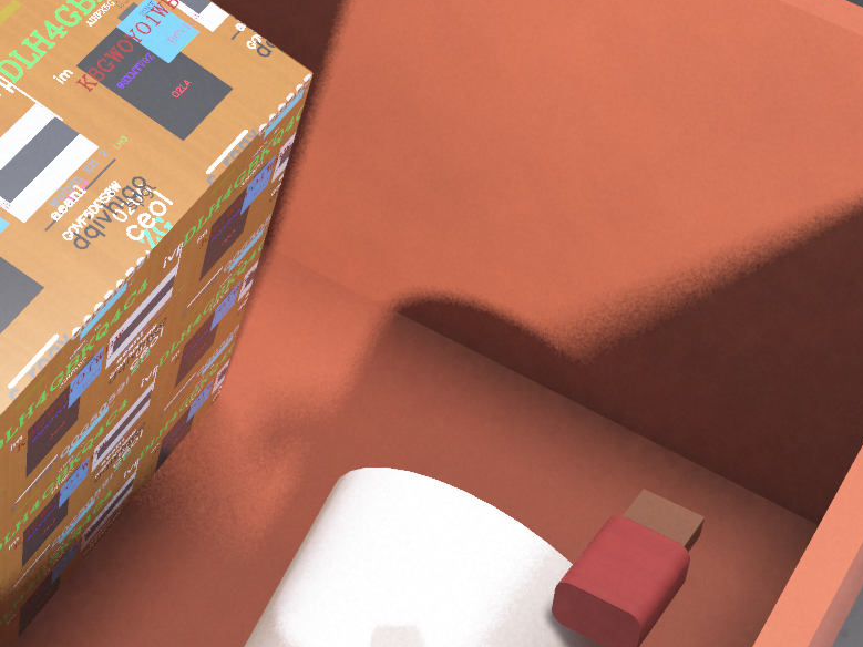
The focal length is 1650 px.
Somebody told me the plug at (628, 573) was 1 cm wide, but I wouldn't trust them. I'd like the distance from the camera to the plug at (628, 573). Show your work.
Physical span ≈ 2.0 cm
Opposite edges: (591, 541), (672, 598)
Apparent span = √((672 − 591)² + (598 − 541)²) = 99 px
Depth = focal length × physical span / apparent span = 1650 × 2.0 / 99 = 33.3 cm
